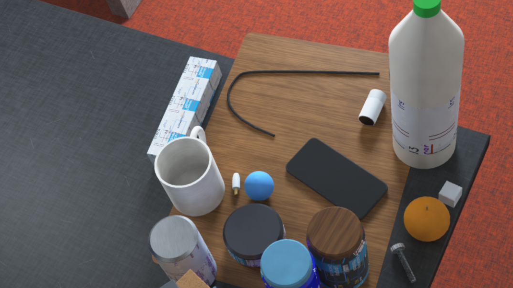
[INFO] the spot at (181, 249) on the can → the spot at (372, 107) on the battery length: 36.8cm
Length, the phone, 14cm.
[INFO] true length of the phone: 14cm
